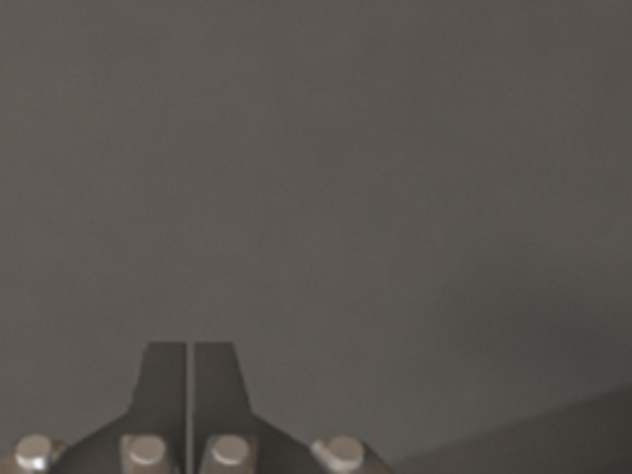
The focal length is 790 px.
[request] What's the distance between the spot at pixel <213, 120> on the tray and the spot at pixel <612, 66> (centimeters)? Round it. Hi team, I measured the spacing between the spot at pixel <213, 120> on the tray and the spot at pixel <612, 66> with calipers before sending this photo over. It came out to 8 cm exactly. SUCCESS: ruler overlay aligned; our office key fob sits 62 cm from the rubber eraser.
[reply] 8 cm
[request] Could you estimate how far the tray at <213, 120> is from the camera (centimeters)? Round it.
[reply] ~17 cm
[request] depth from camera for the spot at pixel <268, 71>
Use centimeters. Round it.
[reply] ~16 cm
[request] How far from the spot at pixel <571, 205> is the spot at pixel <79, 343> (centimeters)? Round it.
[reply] ~12 cm
